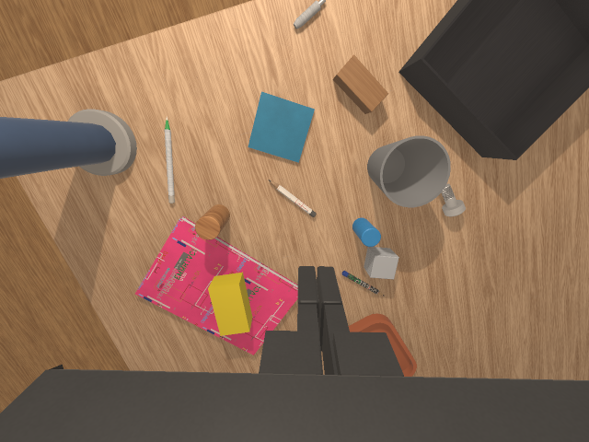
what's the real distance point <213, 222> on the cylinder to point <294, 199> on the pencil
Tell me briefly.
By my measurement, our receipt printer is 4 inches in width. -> Somewhere around 5 inches.
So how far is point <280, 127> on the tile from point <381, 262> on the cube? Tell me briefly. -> That's roughly 10.1 inches.
